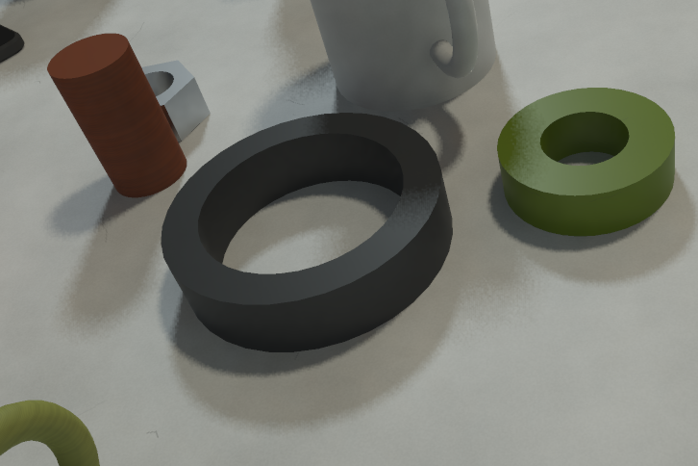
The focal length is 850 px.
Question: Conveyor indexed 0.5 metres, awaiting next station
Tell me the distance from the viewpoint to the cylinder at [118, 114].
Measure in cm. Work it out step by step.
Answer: Real span ≈ 3.2 cm
Edge pixels: (84, 133), (156, 97)
Apparent span = sqrt((156 - 84)^2 + (133 - 97)^2) = 80 px
Distance = focal length * real span / apparent span = 850 * 3.2 / 80 = 34.0 cm
